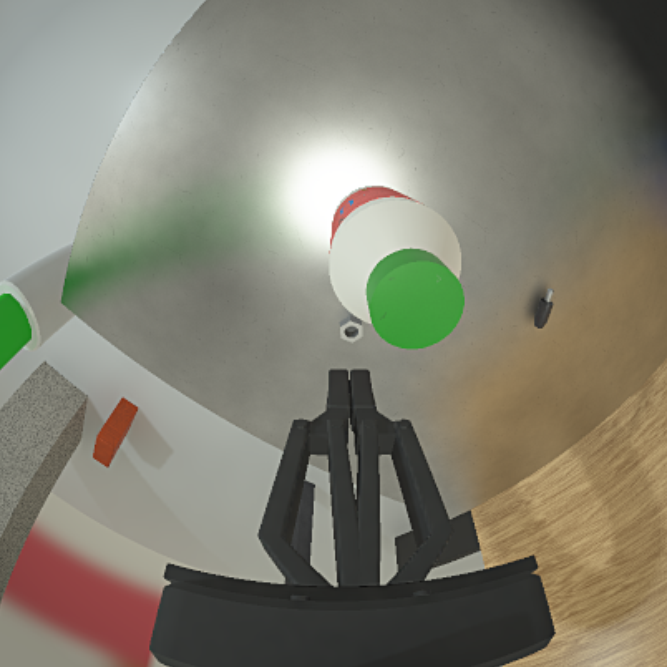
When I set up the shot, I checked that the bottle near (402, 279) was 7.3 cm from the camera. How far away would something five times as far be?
36.5 cm
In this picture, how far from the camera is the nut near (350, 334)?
19.5 cm
